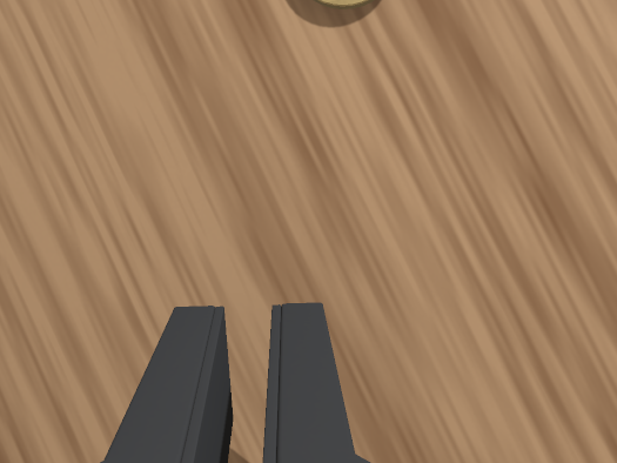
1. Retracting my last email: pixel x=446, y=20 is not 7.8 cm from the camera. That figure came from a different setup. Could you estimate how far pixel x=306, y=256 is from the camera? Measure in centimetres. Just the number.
11.1
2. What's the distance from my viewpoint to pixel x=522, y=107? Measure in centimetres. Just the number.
10.7
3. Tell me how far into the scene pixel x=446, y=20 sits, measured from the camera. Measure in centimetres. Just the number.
10.8
